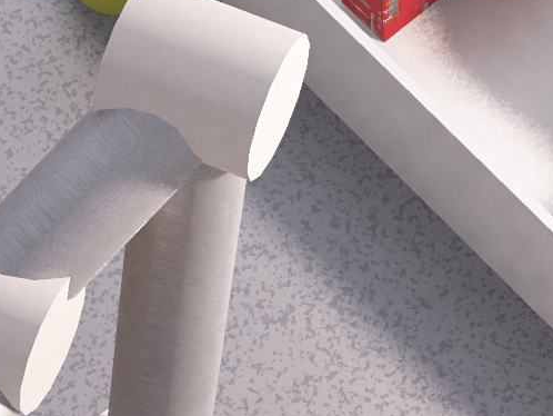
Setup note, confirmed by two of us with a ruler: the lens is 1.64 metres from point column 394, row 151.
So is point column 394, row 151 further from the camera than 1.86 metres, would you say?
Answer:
No.
